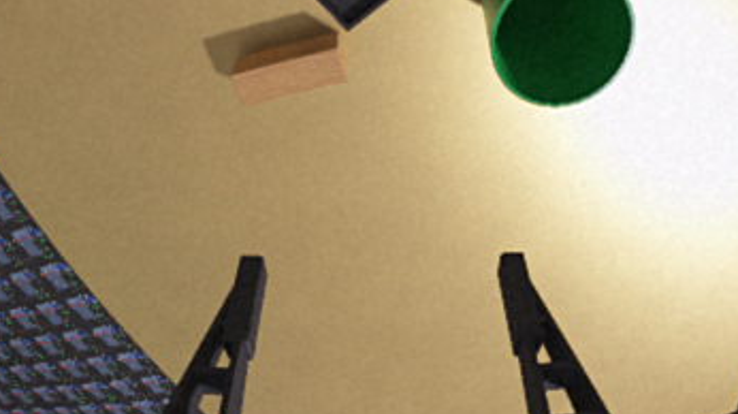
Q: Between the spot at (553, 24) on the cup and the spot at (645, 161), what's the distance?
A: Around 7.4 inches.
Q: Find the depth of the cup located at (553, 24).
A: Around 15.1 inches.
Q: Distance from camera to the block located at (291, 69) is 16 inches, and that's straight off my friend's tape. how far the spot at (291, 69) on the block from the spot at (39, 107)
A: Around 9.7 inches.
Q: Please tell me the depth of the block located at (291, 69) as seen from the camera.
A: 16 inches.
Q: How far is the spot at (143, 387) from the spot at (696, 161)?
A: Around 86.1 inches.
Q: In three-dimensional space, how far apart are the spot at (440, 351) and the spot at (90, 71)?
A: Around 19.2 inches.
